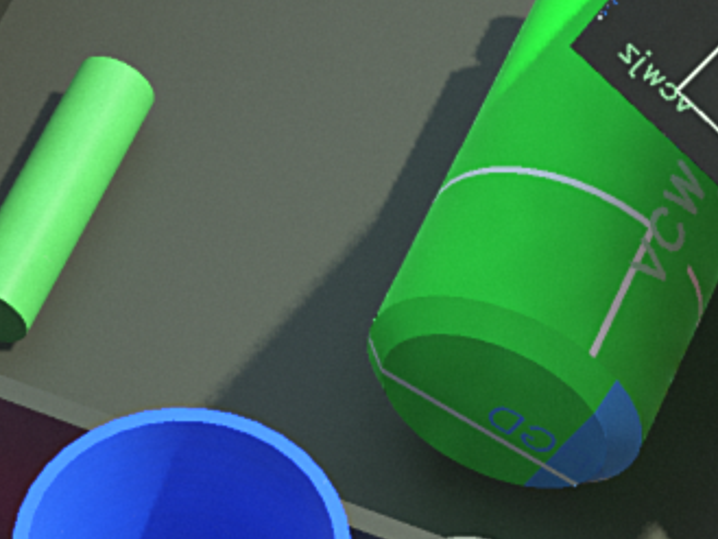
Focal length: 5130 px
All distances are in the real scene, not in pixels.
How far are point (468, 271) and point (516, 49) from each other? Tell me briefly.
Straight-line distance, point (468, 271) to point (516, 49): 7.5 cm.

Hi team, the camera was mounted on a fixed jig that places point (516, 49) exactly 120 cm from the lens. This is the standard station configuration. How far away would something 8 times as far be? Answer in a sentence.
That would be 960 cm.

